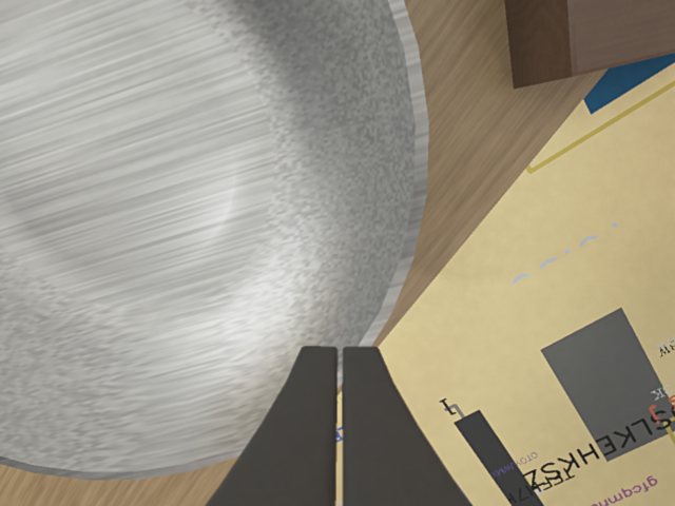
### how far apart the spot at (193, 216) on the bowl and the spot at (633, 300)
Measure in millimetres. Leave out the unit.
150

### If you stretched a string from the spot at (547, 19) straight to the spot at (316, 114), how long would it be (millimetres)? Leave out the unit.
60

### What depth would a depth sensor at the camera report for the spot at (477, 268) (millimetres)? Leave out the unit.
142

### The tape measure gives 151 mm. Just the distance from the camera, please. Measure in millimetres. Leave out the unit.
151

